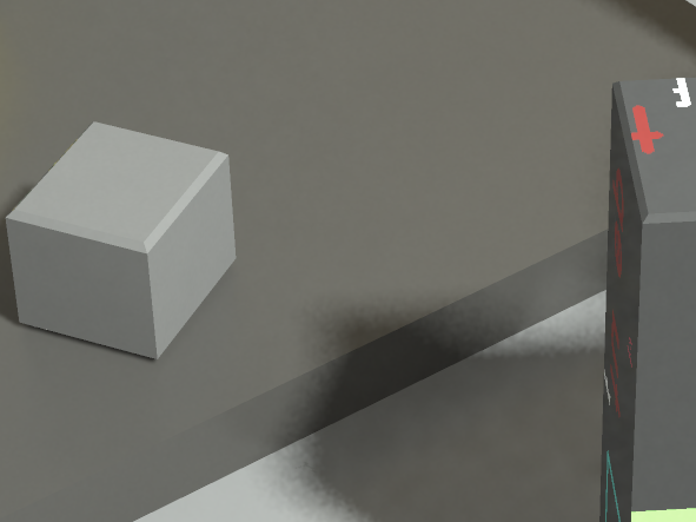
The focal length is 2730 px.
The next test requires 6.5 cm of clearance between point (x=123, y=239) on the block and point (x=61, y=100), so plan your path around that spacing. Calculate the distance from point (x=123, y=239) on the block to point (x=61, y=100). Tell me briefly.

Roughly 7.2 cm in a straight line.

